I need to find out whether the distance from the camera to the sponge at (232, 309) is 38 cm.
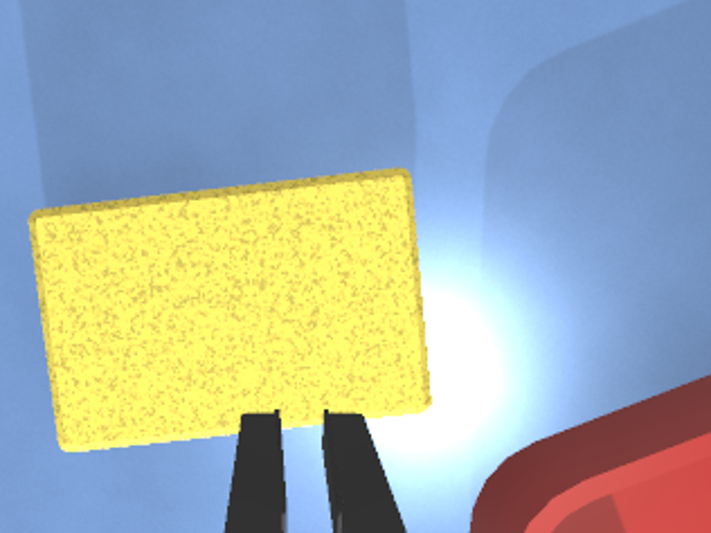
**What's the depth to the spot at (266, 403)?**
22.9 cm

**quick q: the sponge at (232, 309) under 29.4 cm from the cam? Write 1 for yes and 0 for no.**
1

